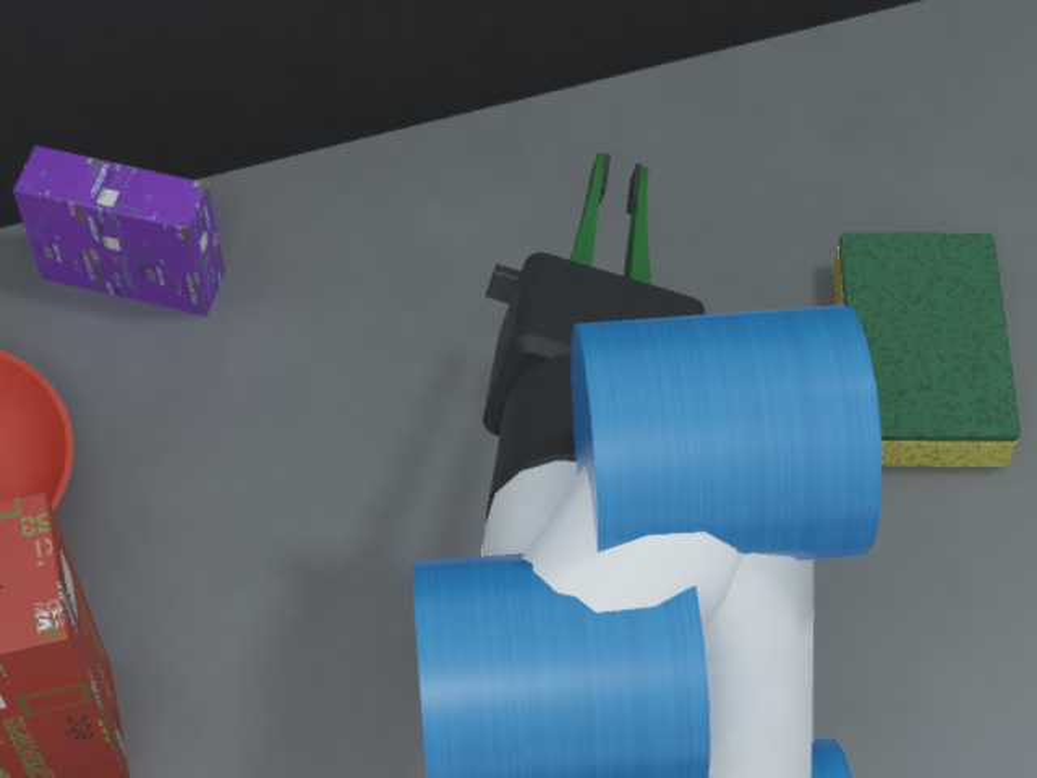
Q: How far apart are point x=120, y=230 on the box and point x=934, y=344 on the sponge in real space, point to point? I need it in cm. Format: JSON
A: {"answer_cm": 37.8}
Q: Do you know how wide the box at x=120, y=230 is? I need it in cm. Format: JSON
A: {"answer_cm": 9.7}
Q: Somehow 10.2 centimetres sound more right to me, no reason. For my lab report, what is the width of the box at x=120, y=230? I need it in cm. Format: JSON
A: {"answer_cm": 9.7}
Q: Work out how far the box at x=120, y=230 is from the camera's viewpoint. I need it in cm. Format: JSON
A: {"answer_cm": 99}
